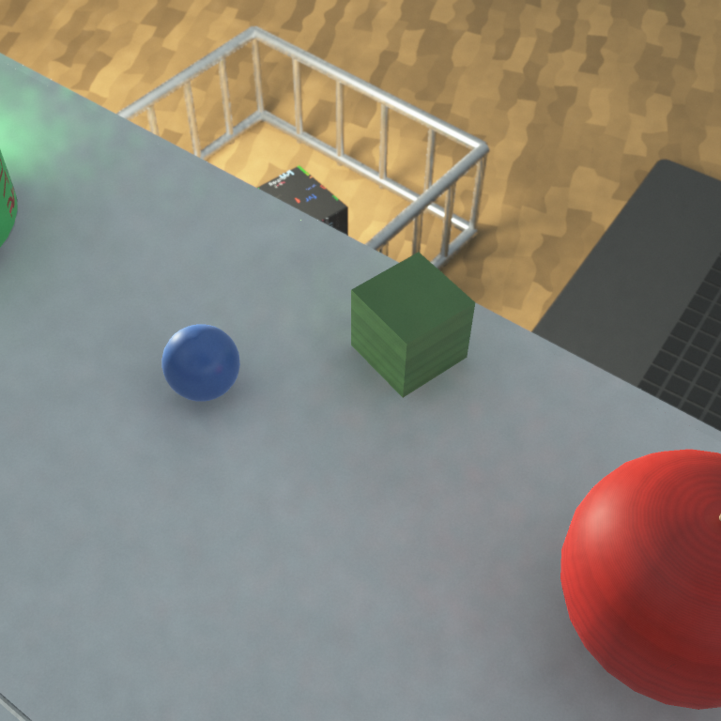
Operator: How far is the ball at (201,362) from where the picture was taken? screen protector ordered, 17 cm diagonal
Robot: 31.3 cm.
